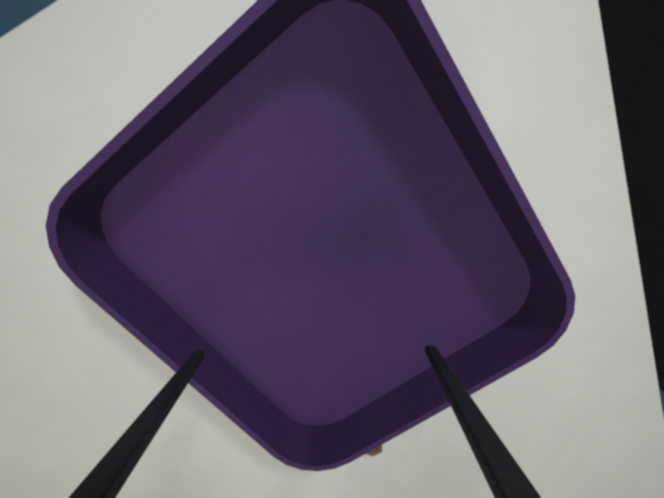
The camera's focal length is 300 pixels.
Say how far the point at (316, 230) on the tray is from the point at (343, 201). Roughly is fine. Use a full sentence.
Measured point to point, the point at (316, 230) on the tray and the point at (343, 201) are 1 inch apart.

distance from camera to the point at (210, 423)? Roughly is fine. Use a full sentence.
In camera coordinates, the point at (210, 423) has a depth of 10 inches.

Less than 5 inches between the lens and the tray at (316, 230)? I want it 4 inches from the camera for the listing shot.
no

